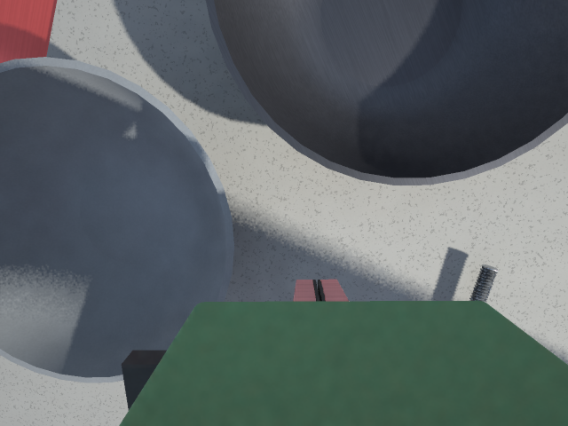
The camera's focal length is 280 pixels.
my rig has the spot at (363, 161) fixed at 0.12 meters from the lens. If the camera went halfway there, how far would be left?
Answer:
That would be 0.06 meters.
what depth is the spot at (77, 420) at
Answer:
0.194 meters from the camera.
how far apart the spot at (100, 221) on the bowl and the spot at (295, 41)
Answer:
I get 0.143 meters.
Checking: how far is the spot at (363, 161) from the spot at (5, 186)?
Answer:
I get 0.175 meters.
